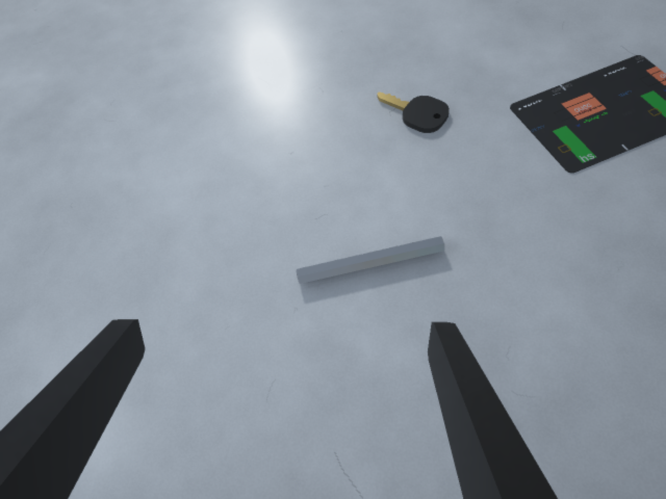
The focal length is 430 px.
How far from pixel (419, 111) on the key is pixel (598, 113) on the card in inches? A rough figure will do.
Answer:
4
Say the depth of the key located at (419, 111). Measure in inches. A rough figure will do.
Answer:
9
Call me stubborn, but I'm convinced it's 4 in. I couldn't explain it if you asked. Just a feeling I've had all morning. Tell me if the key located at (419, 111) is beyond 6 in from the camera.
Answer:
yes
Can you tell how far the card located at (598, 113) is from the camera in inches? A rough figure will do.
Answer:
9
